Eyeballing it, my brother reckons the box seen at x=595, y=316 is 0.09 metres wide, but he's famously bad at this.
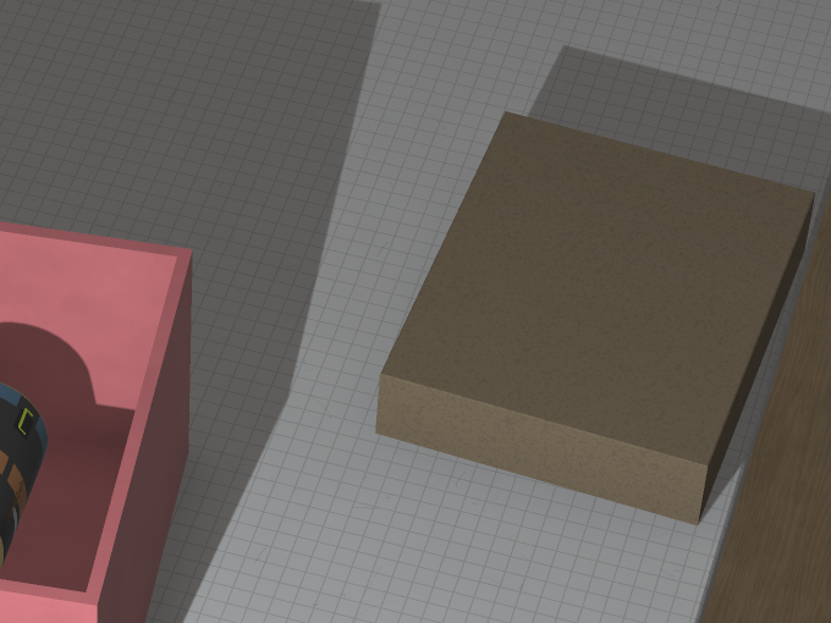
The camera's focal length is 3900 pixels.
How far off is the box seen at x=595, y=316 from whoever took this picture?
Somewhere near 2.28 metres.
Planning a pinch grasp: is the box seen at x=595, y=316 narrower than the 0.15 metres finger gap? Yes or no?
no
